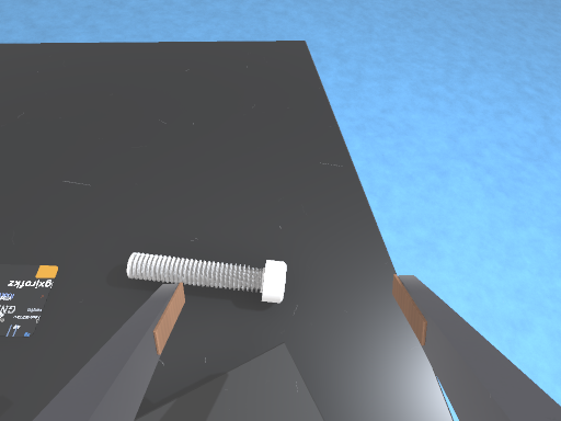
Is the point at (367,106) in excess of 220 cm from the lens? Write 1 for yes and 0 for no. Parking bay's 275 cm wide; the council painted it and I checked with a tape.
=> 0
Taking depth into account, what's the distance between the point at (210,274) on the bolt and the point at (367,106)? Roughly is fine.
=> 153 cm
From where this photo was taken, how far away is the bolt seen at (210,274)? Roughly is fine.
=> 26 cm
